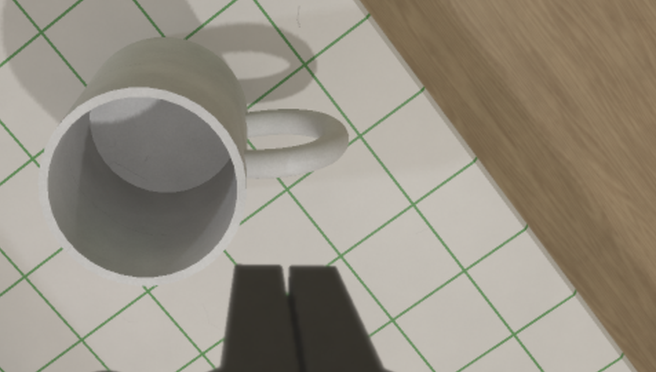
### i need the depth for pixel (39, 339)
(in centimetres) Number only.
44.6

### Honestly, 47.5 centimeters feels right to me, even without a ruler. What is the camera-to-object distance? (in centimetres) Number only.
44.6

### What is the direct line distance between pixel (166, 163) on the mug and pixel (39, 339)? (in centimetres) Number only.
10

